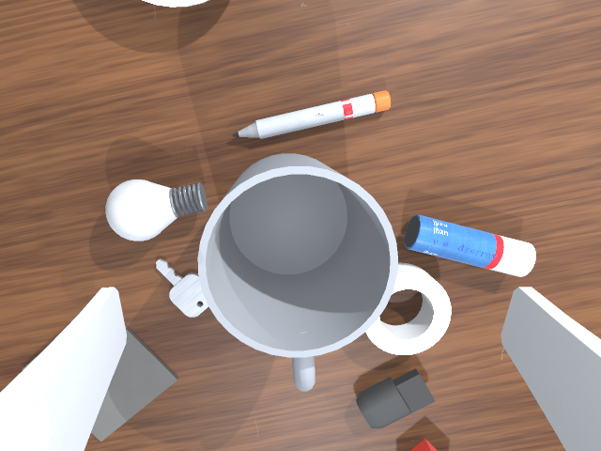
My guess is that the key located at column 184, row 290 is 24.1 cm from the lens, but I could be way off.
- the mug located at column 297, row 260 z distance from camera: 25.8 cm
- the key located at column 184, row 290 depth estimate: 25.8 cm
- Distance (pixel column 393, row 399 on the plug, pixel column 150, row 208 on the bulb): 18.9 cm
